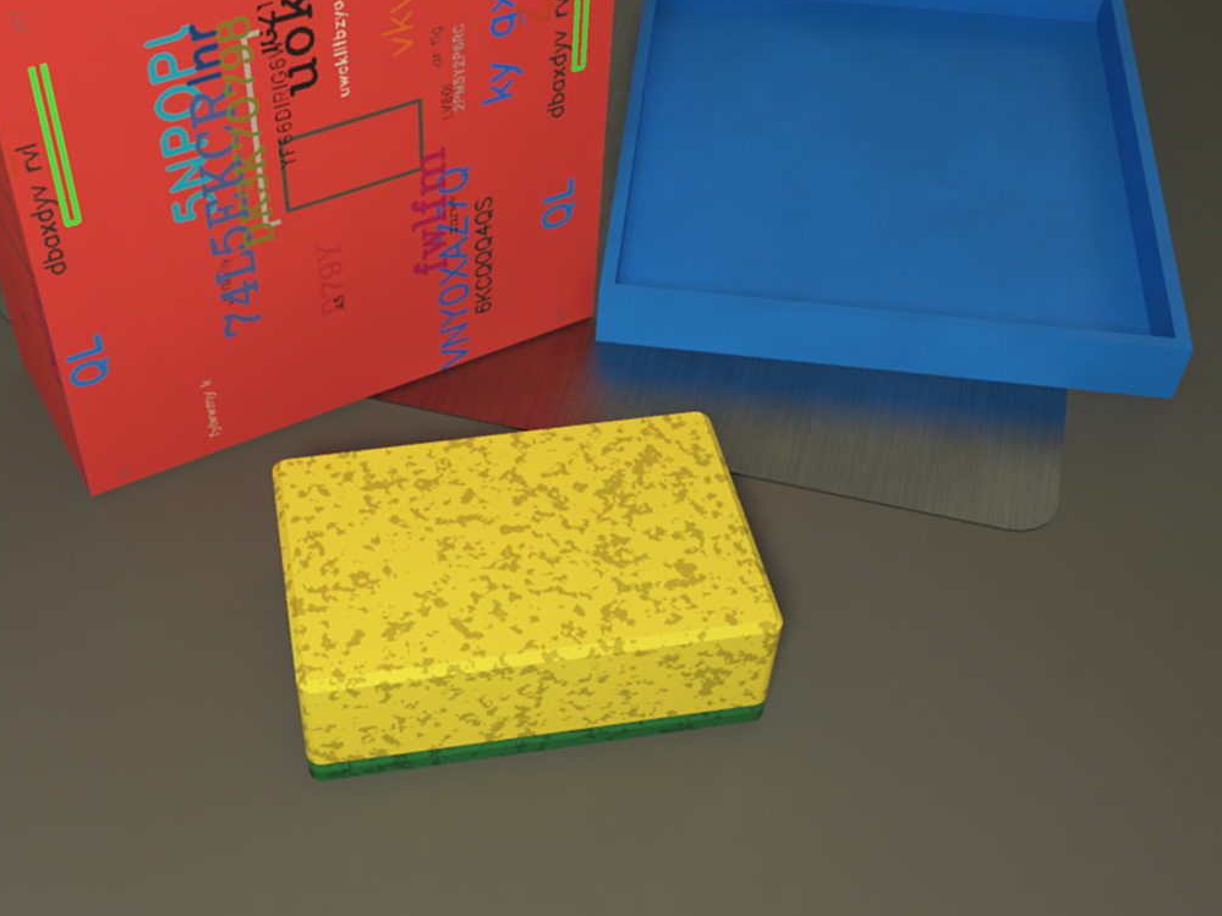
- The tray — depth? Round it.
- It's 54 cm away.
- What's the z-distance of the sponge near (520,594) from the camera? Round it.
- Roughly 38 cm.
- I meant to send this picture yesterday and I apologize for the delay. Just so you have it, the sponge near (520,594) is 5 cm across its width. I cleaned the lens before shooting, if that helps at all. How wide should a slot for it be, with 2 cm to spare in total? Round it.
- That would be 7 cm.
